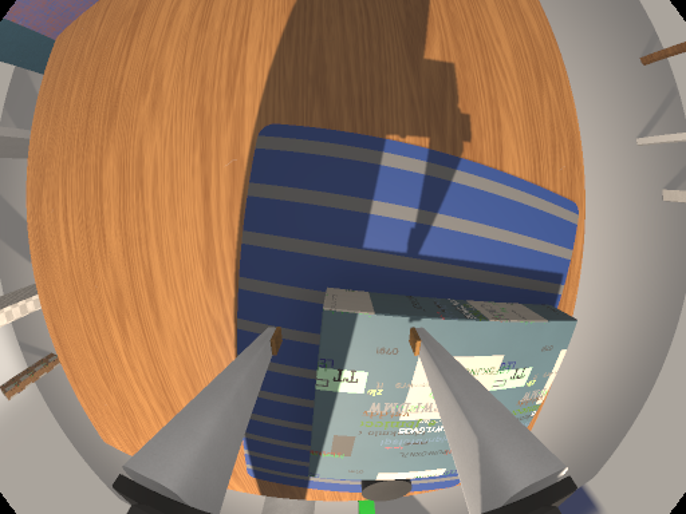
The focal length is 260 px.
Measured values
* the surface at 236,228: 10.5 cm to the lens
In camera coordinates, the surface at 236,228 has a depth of 10.5 cm.
